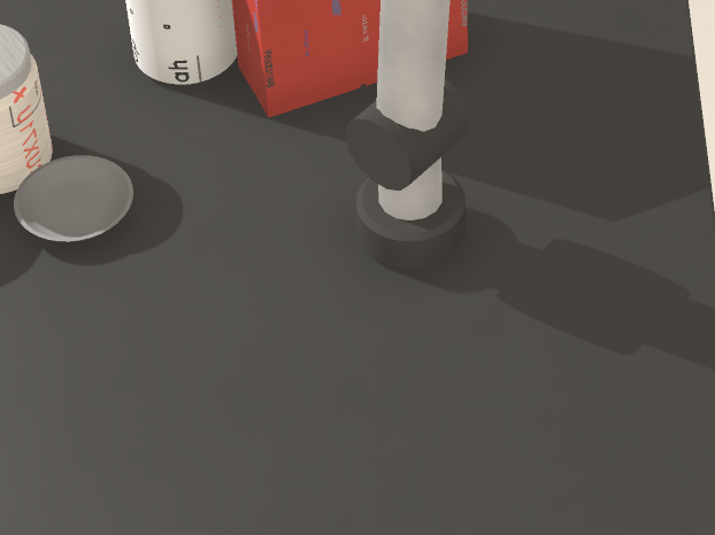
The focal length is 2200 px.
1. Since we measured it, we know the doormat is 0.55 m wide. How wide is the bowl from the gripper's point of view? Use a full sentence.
Edge to edge, the bowl spans 0.08 m.
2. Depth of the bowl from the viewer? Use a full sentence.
In camera coordinates, the bowl has a depth of 1.53 m.
